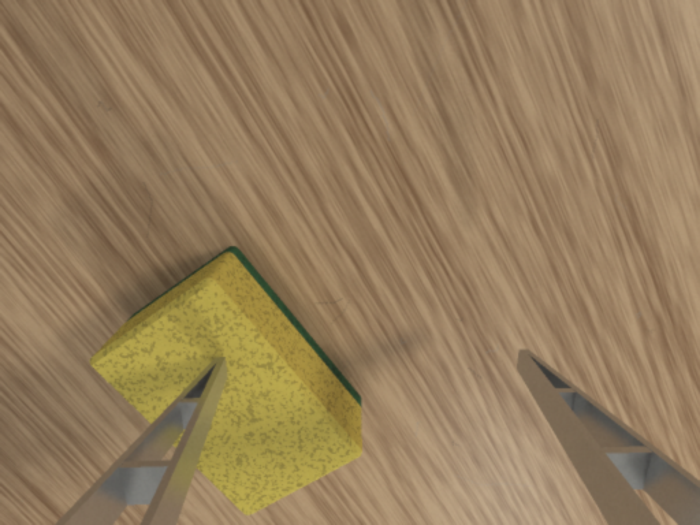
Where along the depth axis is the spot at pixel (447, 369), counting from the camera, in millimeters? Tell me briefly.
Approximately 198 millimeters.
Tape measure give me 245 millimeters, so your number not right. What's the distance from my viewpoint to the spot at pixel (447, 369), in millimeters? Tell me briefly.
245 millimeters.
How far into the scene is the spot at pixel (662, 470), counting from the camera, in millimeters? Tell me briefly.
The depth is 134 millimeters.
